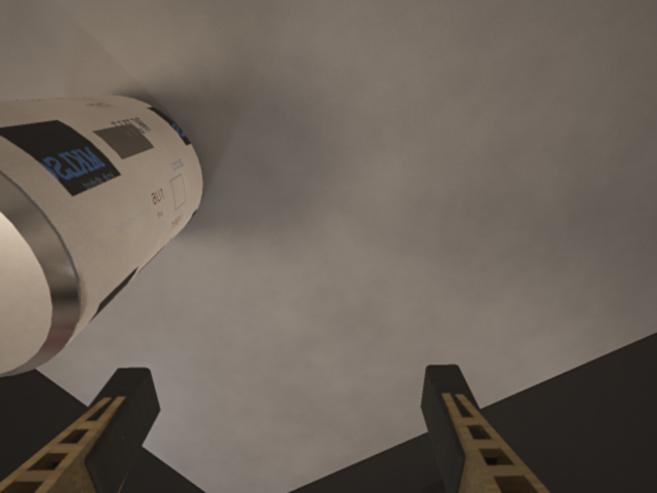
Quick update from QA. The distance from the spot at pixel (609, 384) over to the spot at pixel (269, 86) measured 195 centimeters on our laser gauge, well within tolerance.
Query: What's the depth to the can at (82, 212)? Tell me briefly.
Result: The depth is 9.4 centimeters.
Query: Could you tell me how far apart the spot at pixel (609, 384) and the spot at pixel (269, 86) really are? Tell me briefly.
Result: It's 195 centimeters.
